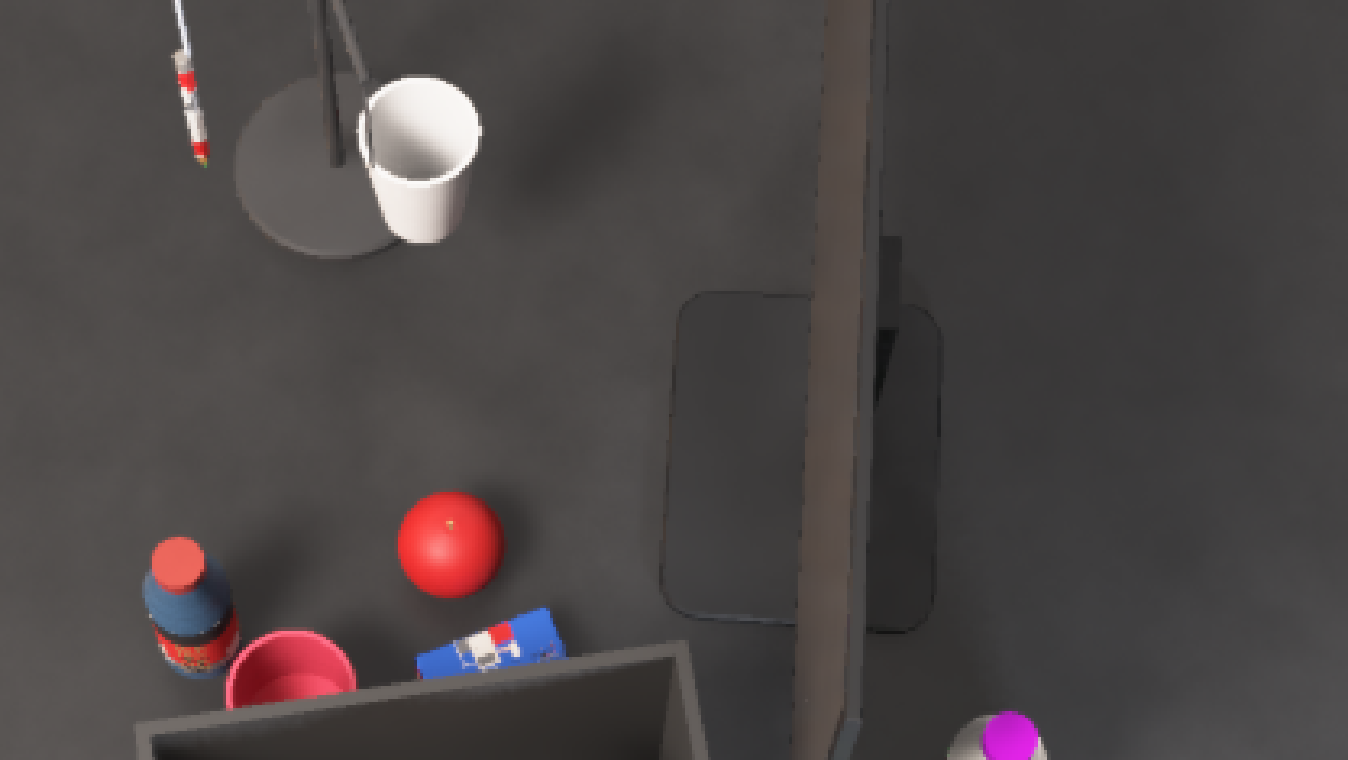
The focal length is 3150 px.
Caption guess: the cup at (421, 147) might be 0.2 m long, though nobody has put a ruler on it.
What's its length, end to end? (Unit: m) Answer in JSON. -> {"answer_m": 0.1}
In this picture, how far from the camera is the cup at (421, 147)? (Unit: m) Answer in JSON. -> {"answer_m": 1.88}
